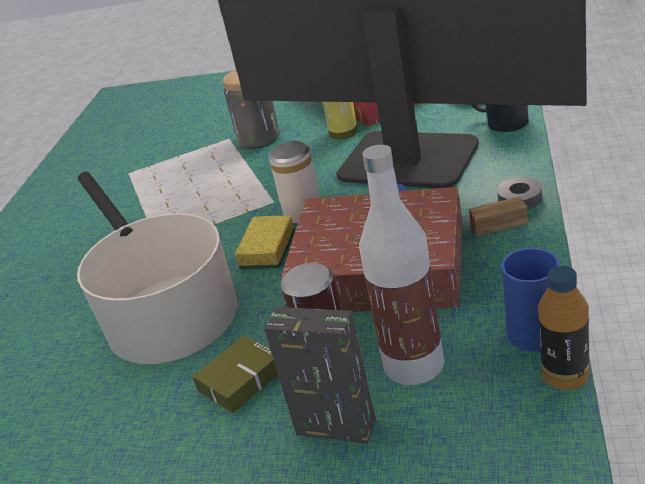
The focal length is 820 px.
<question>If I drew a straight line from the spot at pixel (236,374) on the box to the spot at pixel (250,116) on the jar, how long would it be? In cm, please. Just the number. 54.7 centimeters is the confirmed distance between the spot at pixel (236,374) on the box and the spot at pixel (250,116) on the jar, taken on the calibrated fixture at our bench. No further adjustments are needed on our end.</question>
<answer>54.7</answer>
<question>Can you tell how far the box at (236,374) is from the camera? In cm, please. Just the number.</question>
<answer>85</answer>
